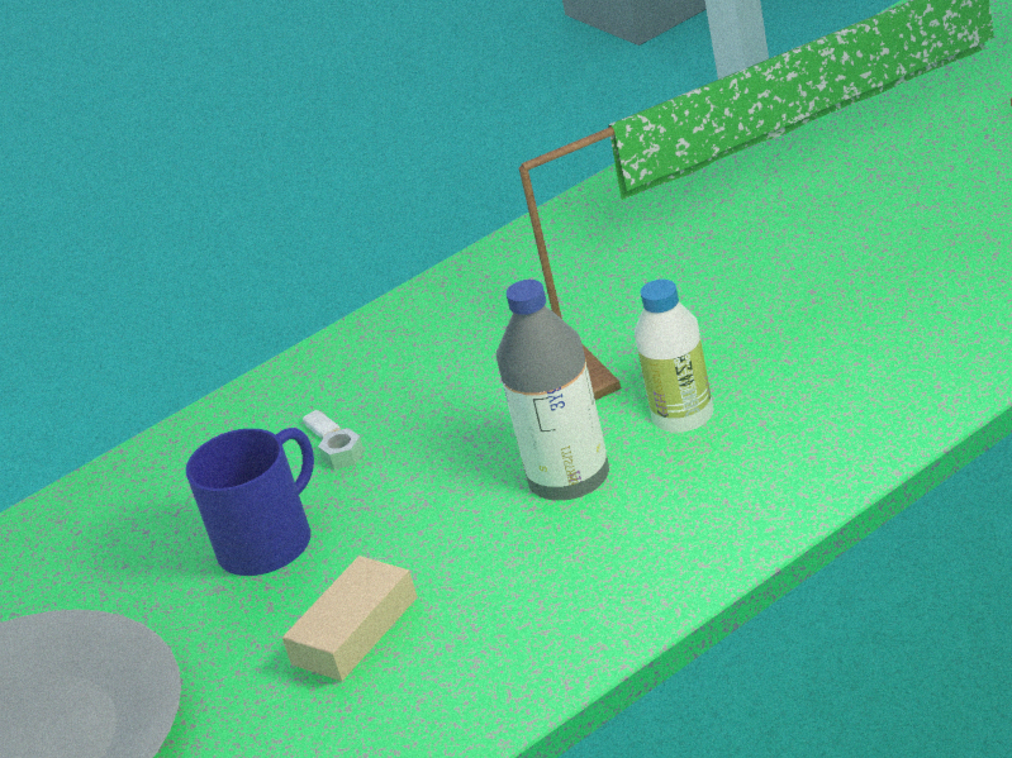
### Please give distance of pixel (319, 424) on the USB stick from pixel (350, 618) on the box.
I get 0.29 m.

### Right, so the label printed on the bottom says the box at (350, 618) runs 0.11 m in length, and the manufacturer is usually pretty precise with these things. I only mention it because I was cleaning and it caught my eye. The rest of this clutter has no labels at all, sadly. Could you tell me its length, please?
No need to estimate: it's 0.11 m.

